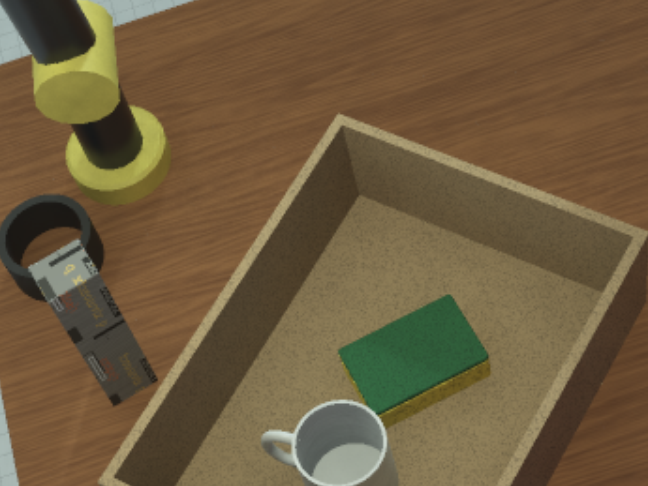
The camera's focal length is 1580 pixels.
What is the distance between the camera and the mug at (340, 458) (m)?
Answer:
about 1.38 m
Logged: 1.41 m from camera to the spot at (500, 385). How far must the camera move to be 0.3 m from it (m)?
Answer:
1.11 m
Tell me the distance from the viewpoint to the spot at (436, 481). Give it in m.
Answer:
about 1.37 m
